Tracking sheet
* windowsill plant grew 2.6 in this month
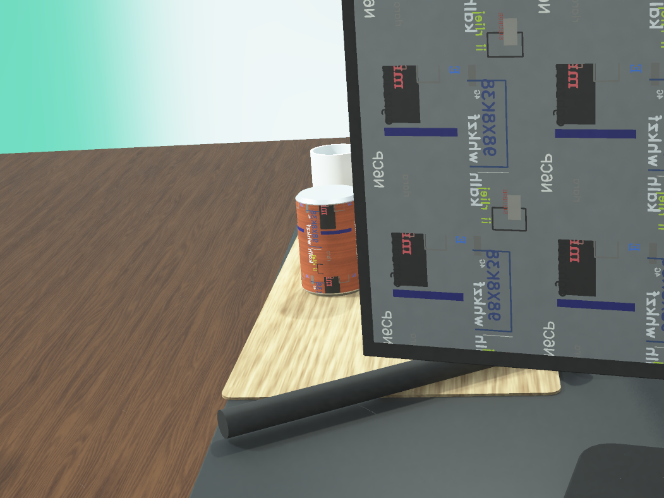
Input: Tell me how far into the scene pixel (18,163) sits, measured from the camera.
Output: 230.4 in
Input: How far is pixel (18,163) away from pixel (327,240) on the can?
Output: 189.3 in
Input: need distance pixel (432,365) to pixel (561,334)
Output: 10 in
